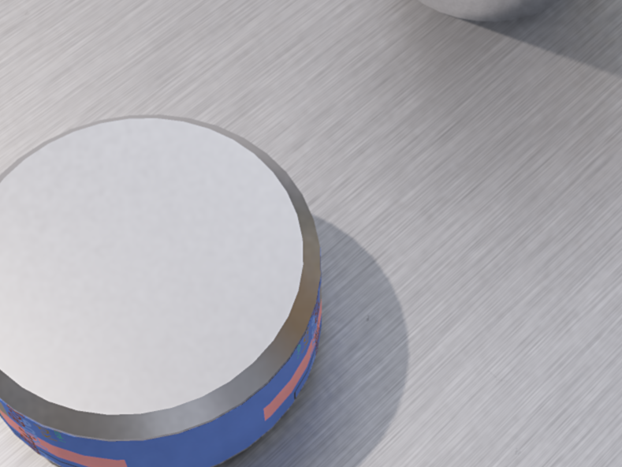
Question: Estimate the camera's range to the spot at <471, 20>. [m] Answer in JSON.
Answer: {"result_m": 0.37}

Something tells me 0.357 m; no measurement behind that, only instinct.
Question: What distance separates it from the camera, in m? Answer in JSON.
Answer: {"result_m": 0.37}

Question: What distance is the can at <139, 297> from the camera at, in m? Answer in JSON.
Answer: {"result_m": 0.286}

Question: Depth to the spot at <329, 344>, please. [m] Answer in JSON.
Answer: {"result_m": 0.318}

